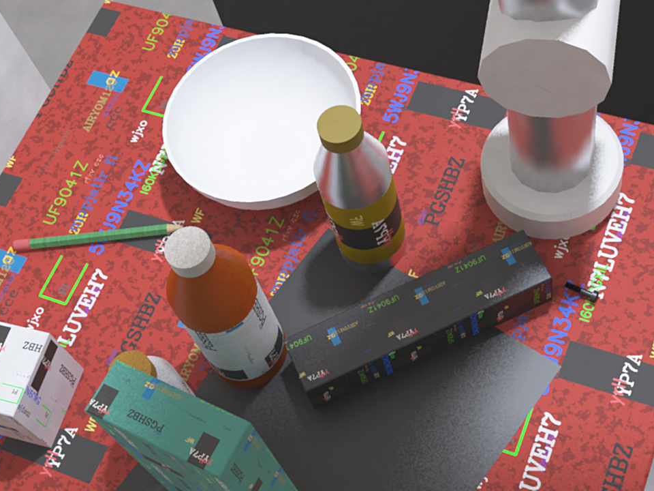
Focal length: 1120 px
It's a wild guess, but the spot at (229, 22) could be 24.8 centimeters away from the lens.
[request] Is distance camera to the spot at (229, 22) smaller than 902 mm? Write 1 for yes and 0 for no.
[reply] 0
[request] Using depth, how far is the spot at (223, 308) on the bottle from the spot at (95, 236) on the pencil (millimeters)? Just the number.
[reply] 226
